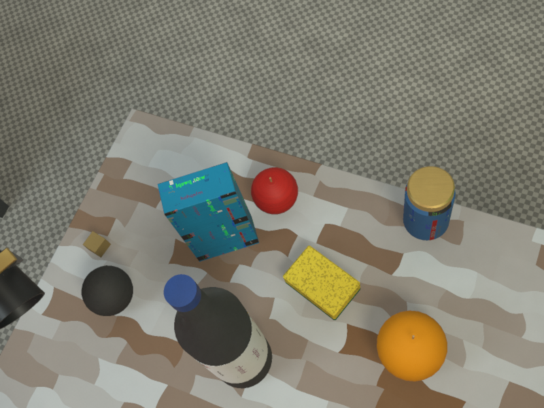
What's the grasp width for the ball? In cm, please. roughly 6.4cm
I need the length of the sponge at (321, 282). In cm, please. roughly 8.7cm
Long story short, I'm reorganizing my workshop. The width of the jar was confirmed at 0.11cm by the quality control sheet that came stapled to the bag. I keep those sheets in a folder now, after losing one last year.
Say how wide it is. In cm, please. About 5.8cm, going by the photo. Is 0.11cm a typo?
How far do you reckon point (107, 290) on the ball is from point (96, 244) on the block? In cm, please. roughly 9.7cm
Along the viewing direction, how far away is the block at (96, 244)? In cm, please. roughly 94.8cm
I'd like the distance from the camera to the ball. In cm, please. roughly 87.5cm
